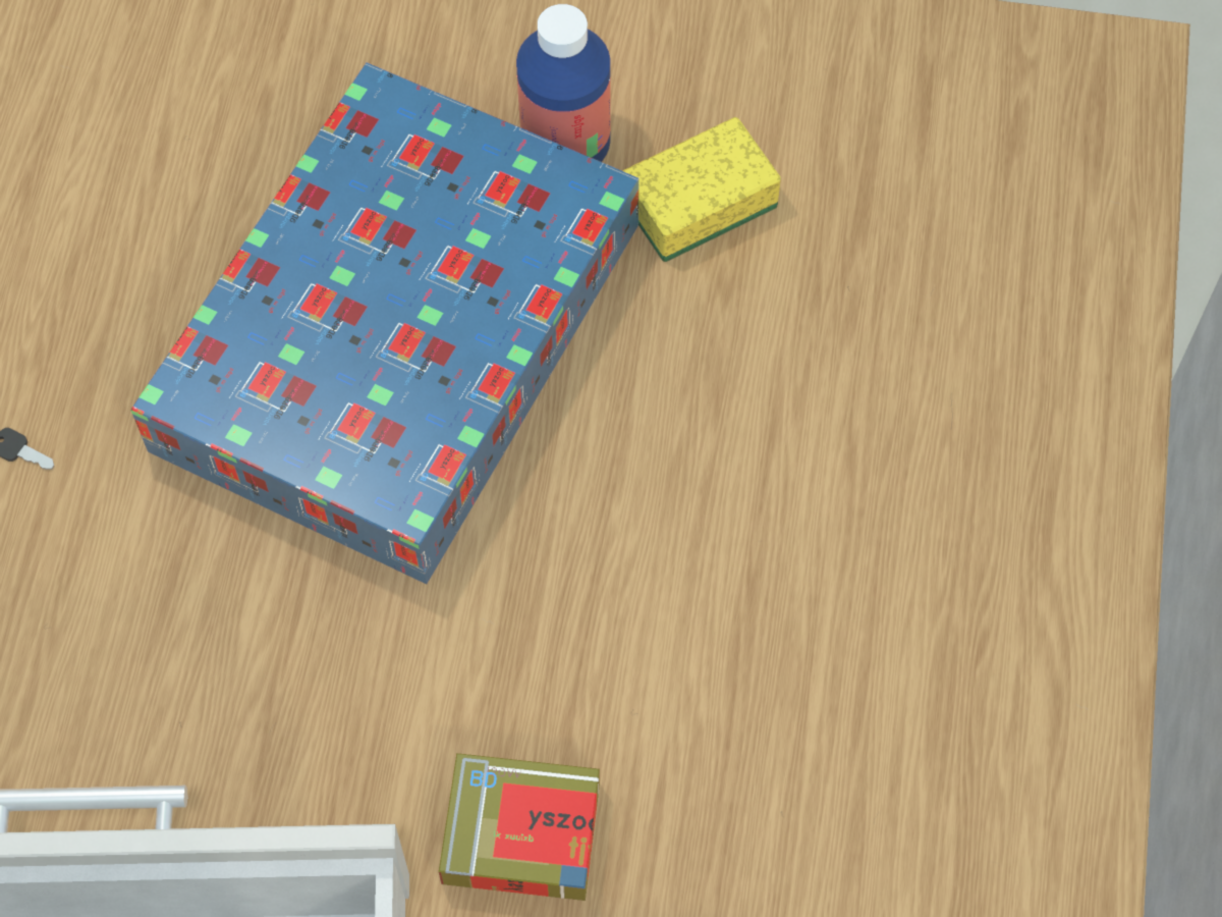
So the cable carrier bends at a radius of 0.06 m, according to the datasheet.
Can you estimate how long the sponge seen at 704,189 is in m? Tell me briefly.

0.09 m or so.

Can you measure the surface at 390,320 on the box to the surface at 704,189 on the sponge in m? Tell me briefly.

Approximately 0.22 m.

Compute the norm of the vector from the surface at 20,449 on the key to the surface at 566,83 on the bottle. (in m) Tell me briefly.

Around 0.4 m, point to point.

